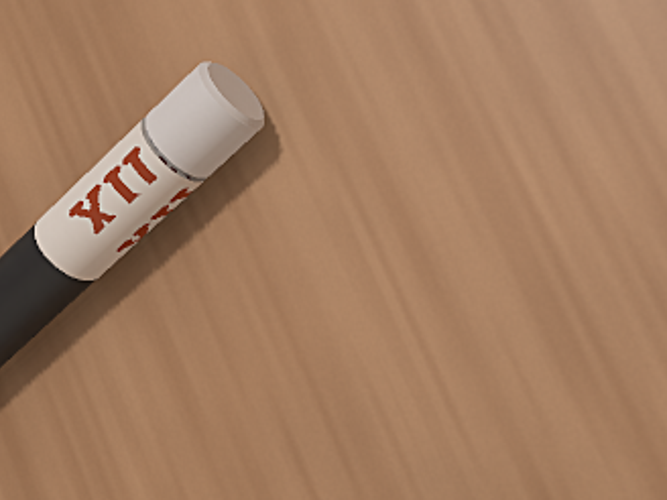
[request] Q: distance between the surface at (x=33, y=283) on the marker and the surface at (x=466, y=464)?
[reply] ~3.1 inches
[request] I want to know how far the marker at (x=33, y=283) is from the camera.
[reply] Looks like 6.8 inches.
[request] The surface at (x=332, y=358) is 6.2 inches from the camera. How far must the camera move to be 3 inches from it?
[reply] It works out to 3.2 inches.
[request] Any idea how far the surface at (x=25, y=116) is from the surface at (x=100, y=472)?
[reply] It comes to 2.6 inches.
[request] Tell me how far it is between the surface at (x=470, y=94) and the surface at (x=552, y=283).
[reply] Straight line: 1.2 inches.
